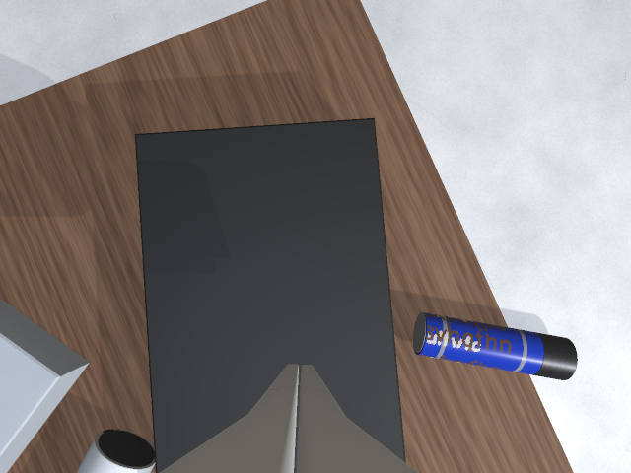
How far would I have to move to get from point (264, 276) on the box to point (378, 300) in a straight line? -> About 4.3 centimeters
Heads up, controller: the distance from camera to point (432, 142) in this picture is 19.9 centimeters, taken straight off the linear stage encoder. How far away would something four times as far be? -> 79.6 centimeters
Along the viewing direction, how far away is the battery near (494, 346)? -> About 17.6 centimeters
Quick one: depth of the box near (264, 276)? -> About 15.7 centimeters
